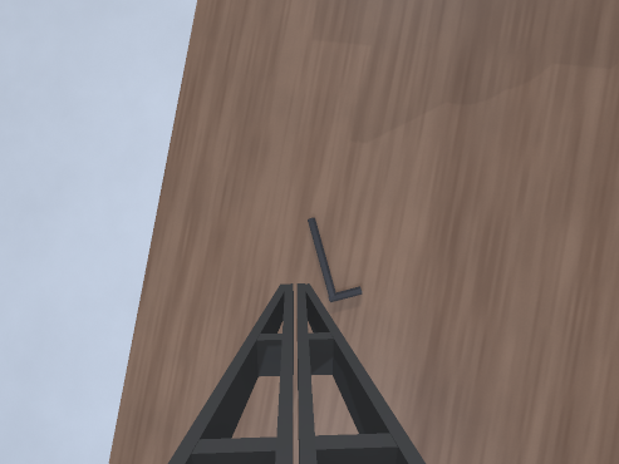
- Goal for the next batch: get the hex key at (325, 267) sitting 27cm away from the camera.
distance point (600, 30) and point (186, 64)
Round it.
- The distance is about 24cm.
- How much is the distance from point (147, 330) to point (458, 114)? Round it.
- approx 23cm
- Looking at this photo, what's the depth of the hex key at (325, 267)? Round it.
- The camera is 21cm from the hex key at (325, 267).
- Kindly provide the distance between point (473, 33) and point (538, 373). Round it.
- Estimated: 19cm.
